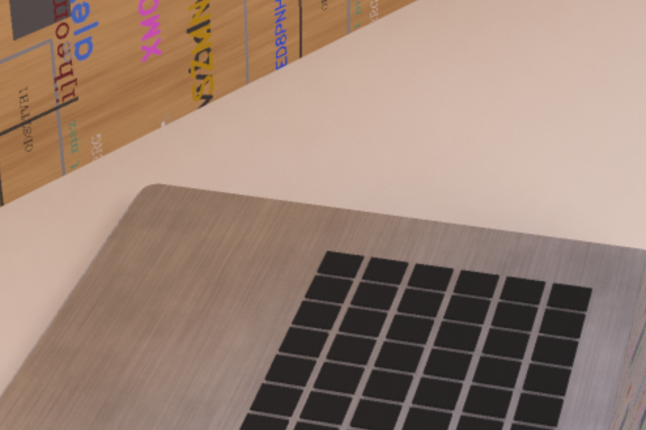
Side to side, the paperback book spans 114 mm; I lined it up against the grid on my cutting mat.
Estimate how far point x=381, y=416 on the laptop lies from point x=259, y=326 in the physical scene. Straight line: 75 mm.
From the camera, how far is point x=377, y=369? It's roughly 697 mm from the lens.
